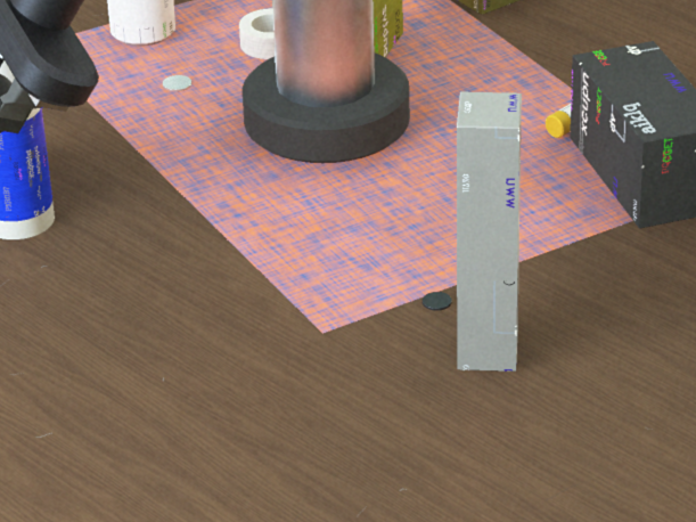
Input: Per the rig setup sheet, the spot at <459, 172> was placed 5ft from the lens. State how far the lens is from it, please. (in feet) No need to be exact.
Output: 5
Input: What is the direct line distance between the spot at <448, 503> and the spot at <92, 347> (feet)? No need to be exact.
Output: 1
